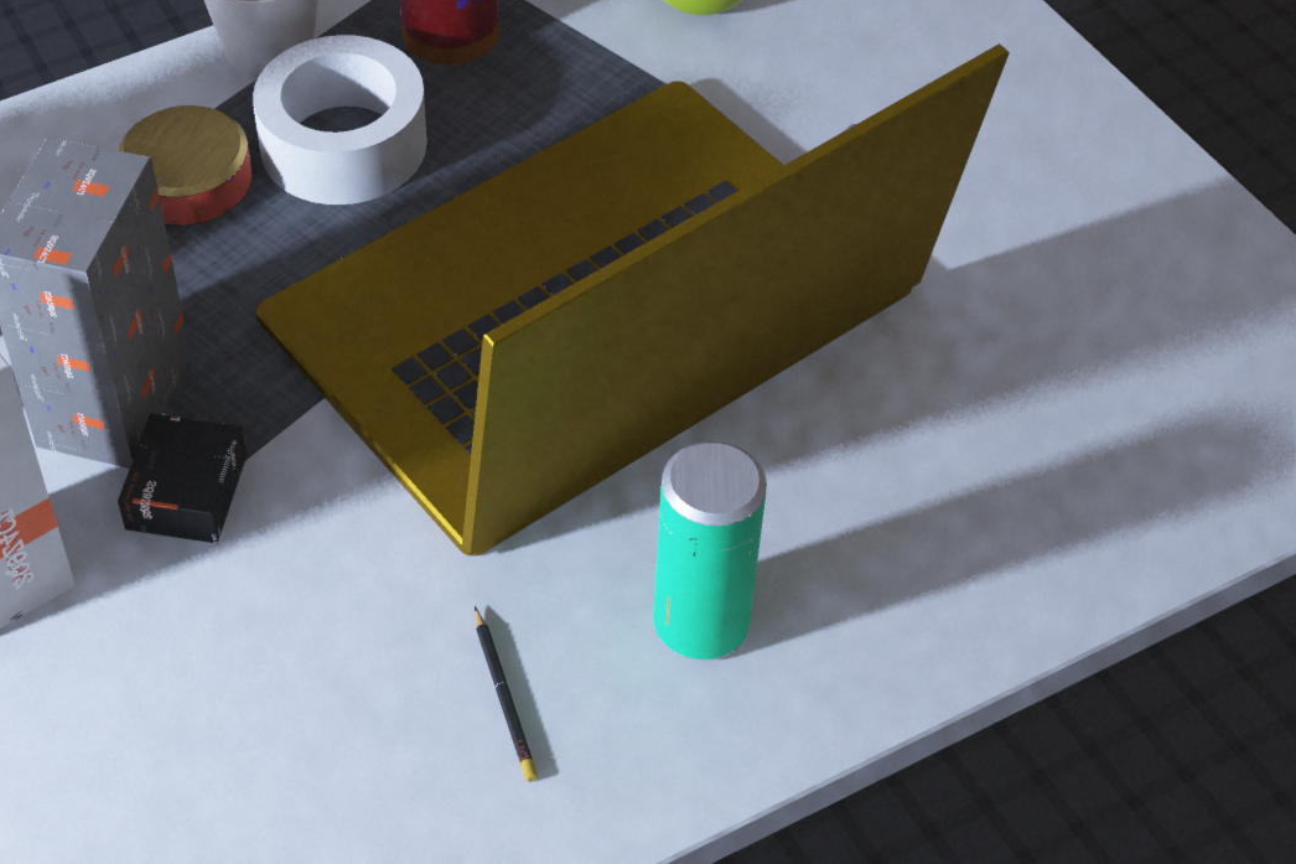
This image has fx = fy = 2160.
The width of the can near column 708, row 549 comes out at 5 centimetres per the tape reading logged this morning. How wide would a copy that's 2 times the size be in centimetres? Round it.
10 centimetres
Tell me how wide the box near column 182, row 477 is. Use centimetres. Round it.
6 centimetres
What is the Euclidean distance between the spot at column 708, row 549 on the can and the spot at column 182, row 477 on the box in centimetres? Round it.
31 centimetres
